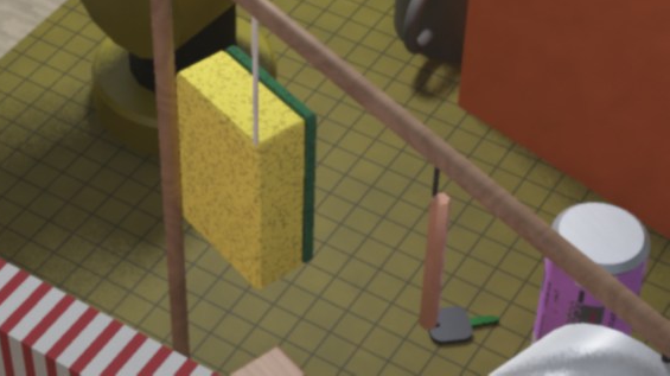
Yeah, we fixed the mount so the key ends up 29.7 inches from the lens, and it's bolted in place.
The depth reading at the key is 29.7 inches.
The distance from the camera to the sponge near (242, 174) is 21.7 inches.
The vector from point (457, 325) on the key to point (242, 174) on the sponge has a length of 9.6 inches.
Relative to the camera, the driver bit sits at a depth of 18.4 inches.
